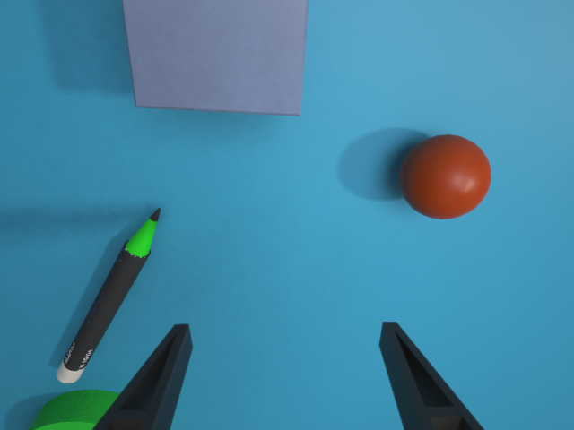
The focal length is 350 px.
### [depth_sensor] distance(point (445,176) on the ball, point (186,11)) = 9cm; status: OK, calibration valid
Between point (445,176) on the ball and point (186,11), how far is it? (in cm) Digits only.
9

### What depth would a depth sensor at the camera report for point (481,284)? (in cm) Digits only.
17.2

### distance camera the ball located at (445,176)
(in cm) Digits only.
11.5

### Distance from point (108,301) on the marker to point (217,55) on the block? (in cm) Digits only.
12.4

